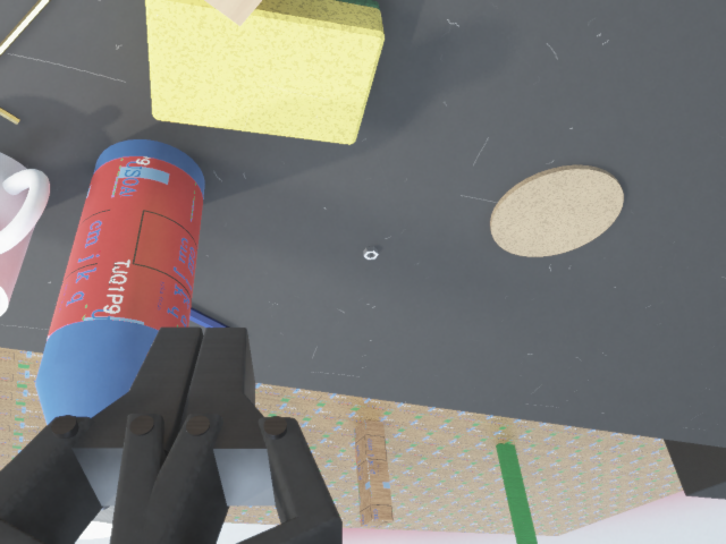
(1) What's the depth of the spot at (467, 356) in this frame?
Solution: around 61.1 cm
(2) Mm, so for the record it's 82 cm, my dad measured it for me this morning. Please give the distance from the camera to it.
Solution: 82 cm
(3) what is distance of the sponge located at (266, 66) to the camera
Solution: around 38.4 cm
